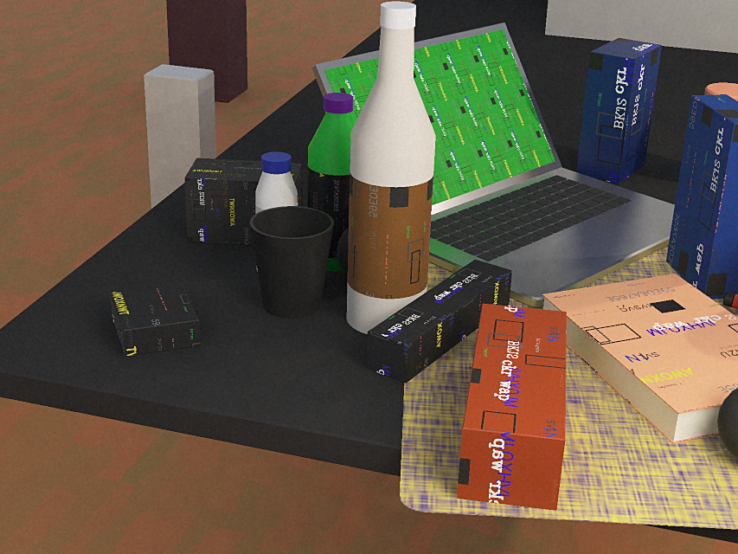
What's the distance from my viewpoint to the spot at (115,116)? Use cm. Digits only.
367.1
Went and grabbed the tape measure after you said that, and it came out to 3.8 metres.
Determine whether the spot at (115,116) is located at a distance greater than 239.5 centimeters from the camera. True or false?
true
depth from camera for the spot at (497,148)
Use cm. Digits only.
145.6
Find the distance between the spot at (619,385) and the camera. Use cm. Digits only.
102.7
